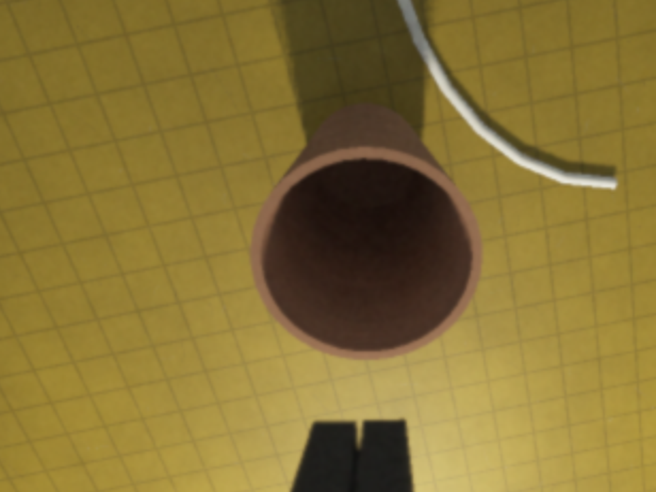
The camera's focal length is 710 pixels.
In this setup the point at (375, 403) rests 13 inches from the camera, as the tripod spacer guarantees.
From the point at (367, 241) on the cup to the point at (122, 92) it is 4.2 inches.
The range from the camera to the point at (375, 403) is 13 inches.
